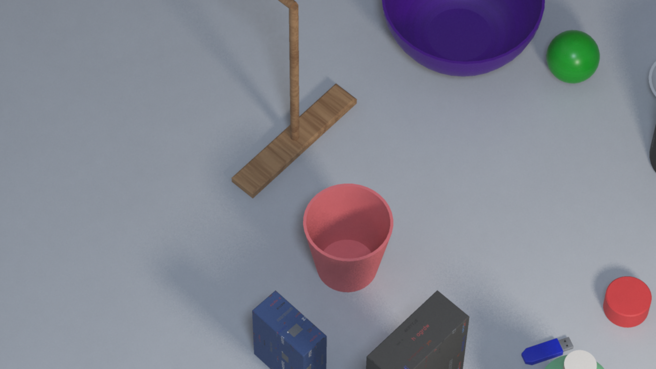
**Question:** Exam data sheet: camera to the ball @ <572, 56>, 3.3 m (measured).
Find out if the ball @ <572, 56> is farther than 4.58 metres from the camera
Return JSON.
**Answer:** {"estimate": false}

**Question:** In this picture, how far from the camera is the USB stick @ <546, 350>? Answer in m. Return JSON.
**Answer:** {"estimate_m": 3.12}

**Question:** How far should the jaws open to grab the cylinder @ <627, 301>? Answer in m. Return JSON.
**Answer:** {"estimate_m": 0.06}

